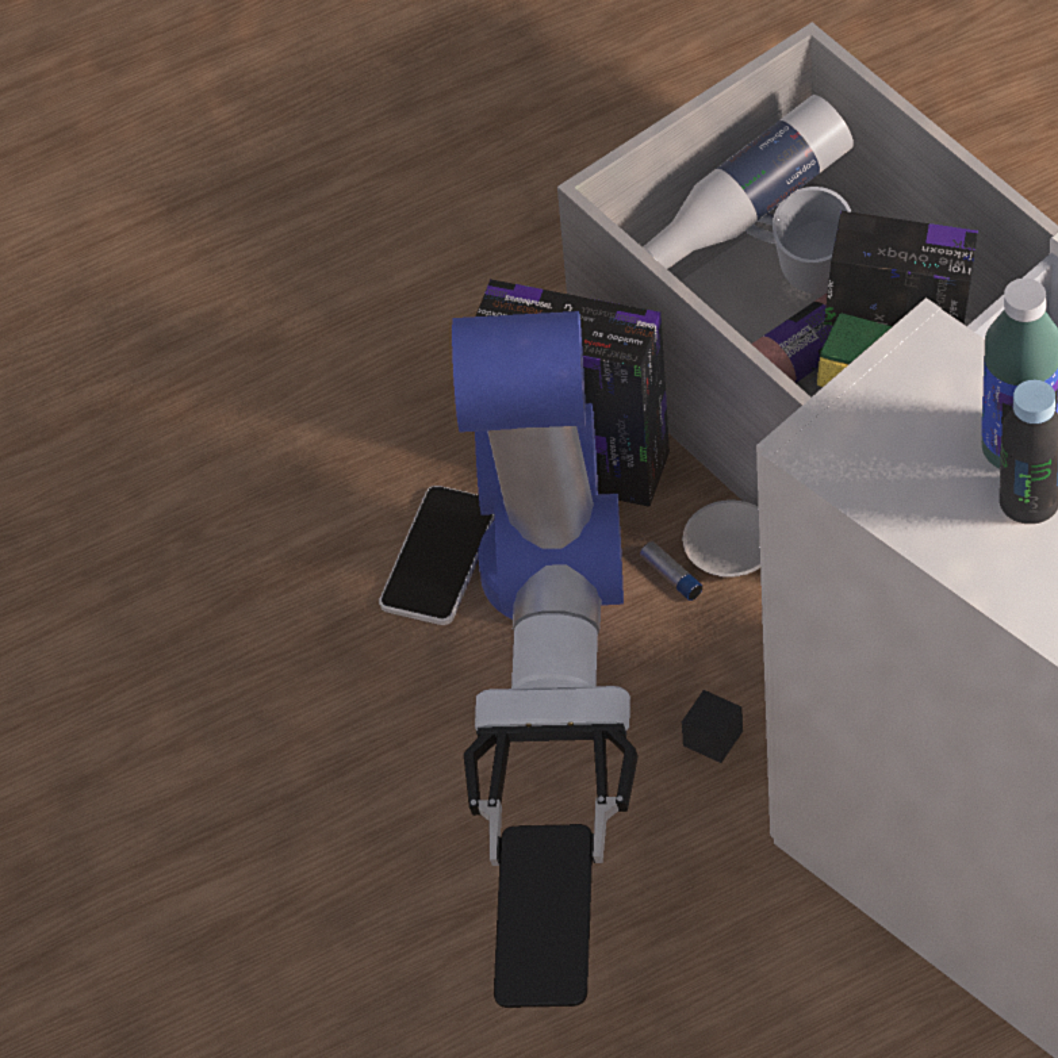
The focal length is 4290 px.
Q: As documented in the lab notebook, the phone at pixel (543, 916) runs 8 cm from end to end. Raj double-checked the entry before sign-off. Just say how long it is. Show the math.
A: Actual size = 8.0 cm (your figure)
Answer: 8.0 cm
